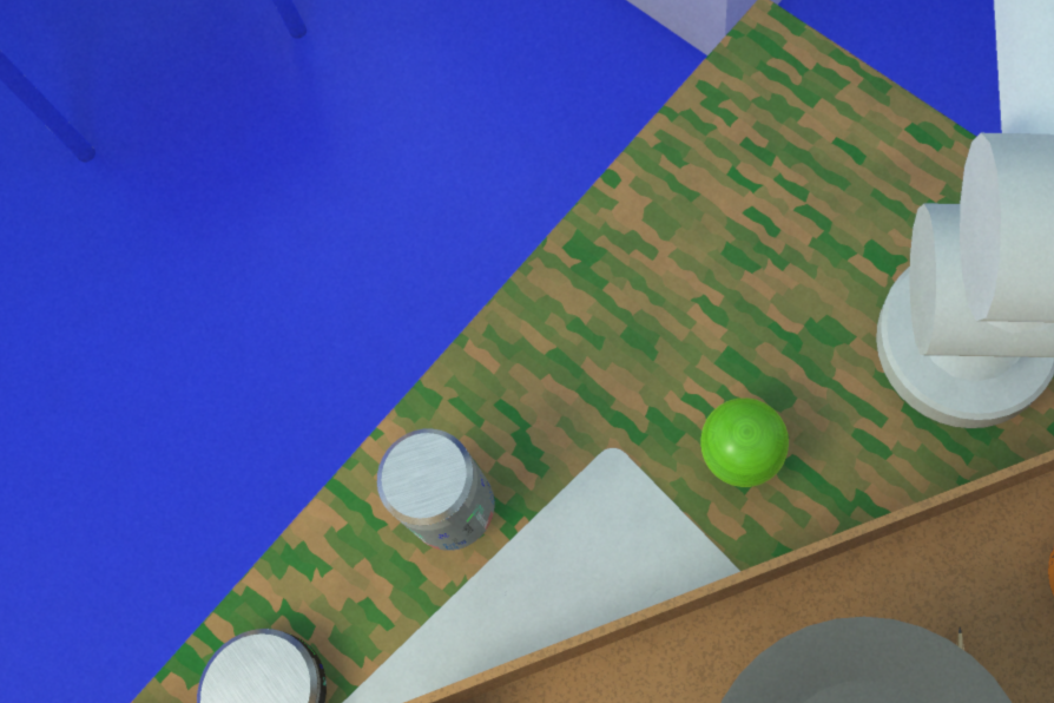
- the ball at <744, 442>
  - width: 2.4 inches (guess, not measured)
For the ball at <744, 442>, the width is 2.5 inches.
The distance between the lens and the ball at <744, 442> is 37.9 inches.
